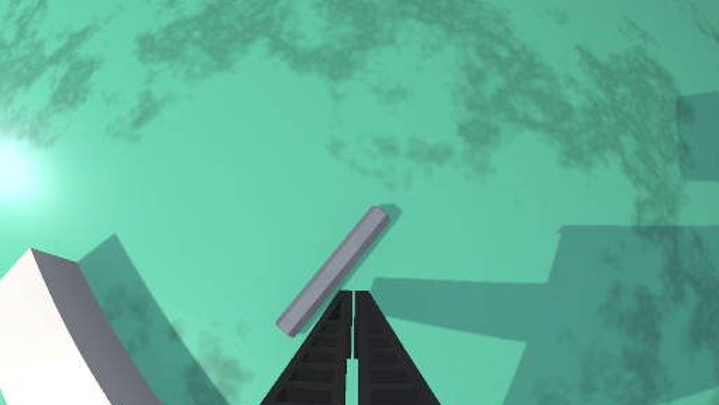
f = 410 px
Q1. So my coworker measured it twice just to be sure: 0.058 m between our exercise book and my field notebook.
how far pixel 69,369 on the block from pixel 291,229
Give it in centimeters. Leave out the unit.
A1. 10.1

